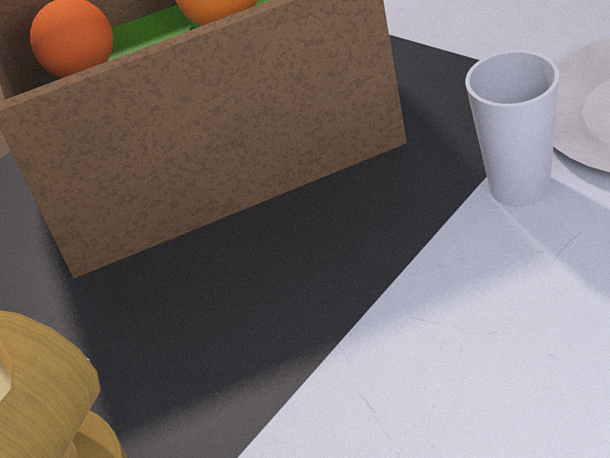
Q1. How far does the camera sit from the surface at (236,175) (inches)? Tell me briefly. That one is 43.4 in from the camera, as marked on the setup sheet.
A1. The surface at (236,175) sits 43.4 in from the camera.

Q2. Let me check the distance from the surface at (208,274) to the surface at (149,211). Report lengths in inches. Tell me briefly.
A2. Straight-line distance, the surface at (208,274) to the surface at (149,211): 3.5 in.

